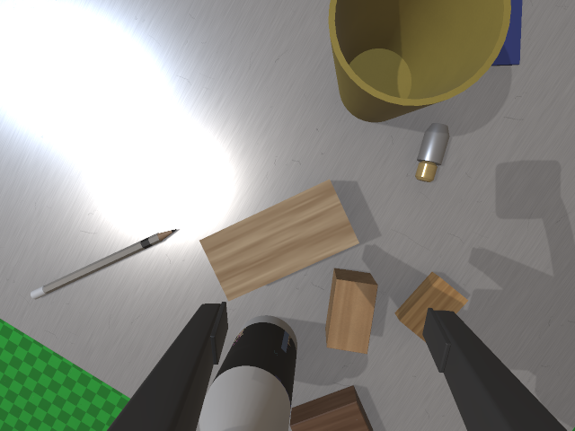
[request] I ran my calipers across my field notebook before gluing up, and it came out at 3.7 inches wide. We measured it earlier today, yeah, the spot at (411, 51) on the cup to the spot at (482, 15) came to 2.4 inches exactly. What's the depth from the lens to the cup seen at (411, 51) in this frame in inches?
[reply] 7.7 inches
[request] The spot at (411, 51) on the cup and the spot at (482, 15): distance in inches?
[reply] 2.4 inches
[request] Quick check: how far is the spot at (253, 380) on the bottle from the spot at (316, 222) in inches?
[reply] 3.3 inches
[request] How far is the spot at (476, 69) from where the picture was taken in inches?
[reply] 5.1 inches
